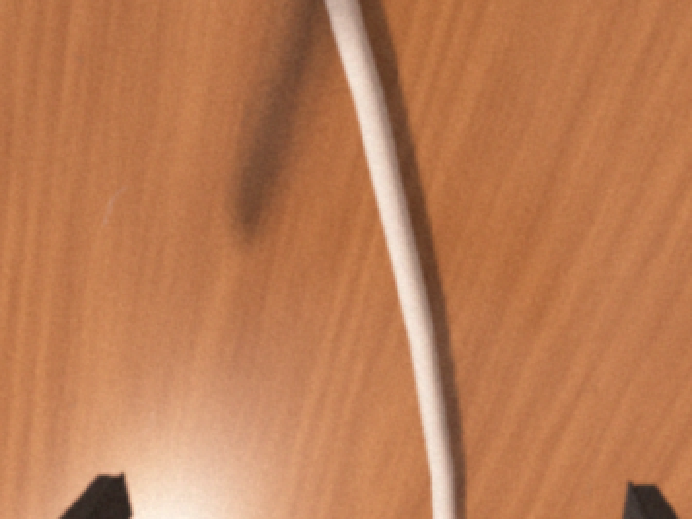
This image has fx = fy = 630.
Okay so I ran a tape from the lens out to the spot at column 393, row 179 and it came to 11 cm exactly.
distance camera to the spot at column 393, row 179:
11 cm
